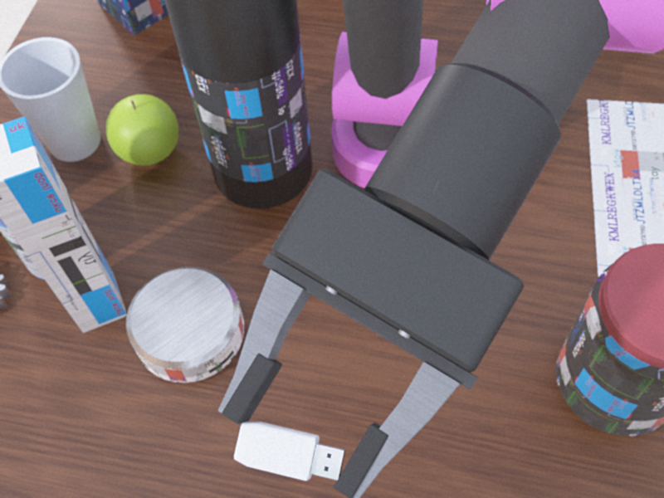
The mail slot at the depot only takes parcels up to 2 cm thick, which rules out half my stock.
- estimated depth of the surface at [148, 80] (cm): 76
